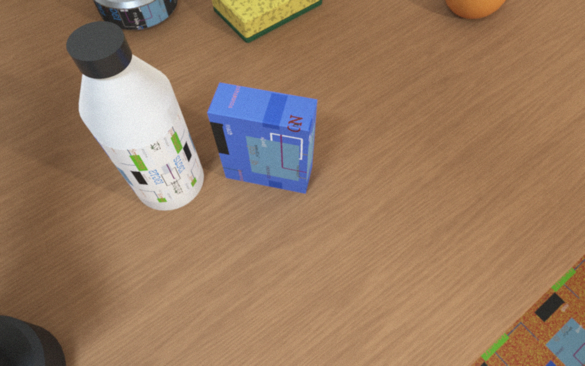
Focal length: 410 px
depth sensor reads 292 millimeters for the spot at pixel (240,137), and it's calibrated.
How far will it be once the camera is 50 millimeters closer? 242 millimeters
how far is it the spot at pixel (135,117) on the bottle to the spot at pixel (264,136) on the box approximately 84 millimeters
